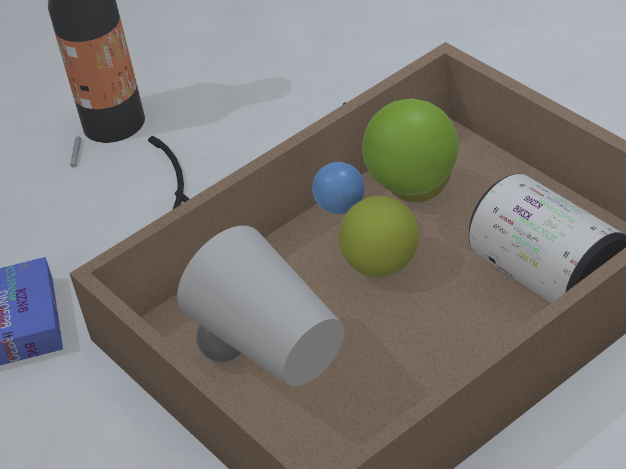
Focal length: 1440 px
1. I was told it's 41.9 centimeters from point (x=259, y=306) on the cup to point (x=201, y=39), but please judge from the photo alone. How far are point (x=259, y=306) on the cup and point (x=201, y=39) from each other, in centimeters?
about 51.2 cm
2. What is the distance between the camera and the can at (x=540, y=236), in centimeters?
about 108.2 cm
